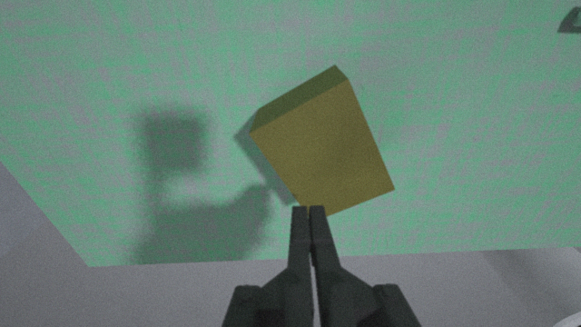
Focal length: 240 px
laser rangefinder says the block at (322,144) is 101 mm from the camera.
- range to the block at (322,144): 101 mm.
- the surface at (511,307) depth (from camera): 1665 mm.
